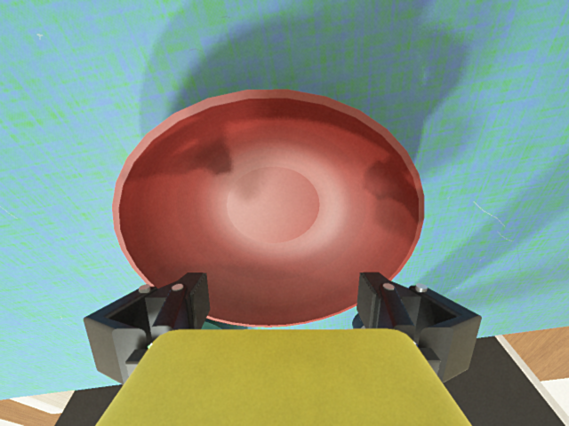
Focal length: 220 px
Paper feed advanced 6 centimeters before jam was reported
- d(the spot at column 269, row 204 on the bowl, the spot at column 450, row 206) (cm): 15
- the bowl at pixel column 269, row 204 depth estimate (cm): 17
